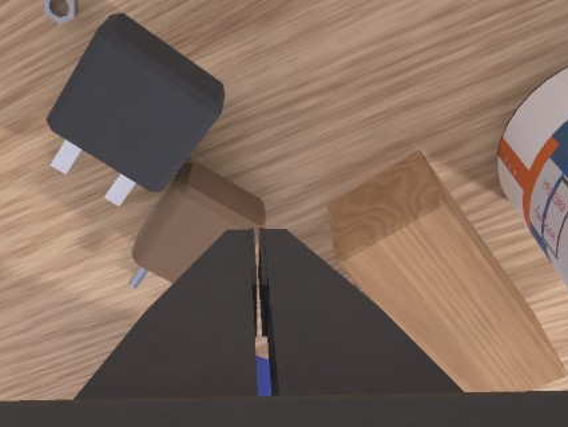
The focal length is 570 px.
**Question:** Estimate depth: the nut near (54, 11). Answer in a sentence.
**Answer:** That's 7 inches.

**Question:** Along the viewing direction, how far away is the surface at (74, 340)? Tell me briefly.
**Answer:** Close to 10.3 inches.

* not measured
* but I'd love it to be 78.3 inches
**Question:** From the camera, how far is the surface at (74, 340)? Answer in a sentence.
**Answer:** The camera is 10.3 inches from the surface at (74, 340).

